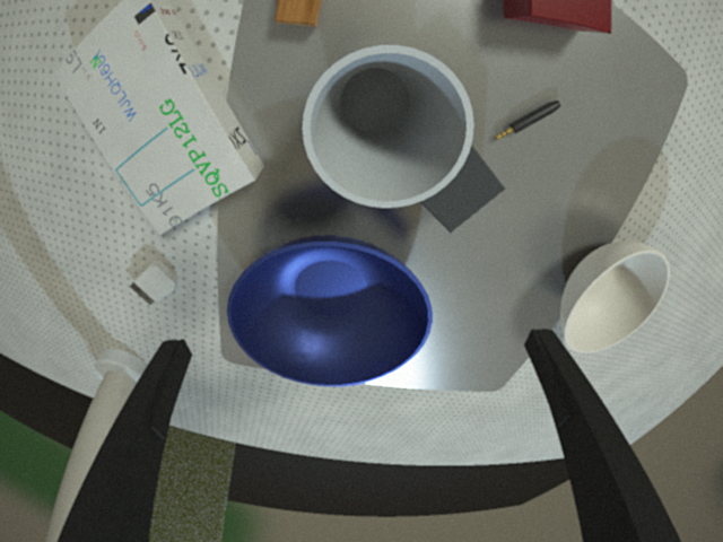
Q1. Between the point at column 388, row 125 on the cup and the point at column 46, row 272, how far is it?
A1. 0.37 m.

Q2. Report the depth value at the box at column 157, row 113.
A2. 0.157 m.

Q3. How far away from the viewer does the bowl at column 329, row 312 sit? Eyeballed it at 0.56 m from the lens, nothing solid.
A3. 0.286 m.

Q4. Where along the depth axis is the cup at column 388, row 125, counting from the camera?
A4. 0.194 m.

